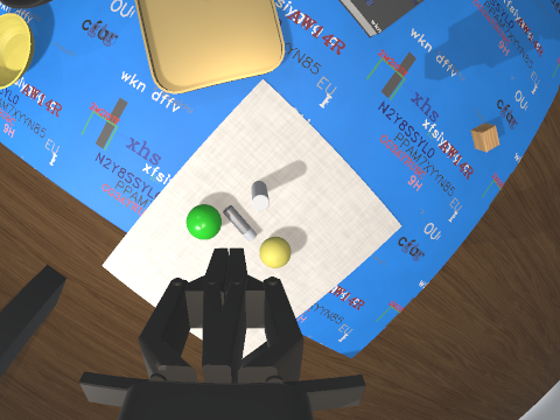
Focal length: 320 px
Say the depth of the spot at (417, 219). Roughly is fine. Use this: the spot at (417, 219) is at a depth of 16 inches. The camera is 16 inches from the spot at (417, 219).
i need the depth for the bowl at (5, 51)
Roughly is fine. The depth is 11 inches.
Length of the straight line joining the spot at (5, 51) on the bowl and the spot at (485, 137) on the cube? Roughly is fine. 25 inches
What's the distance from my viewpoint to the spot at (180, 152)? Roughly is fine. The camera is 14 inches from the spot at (180, 152).
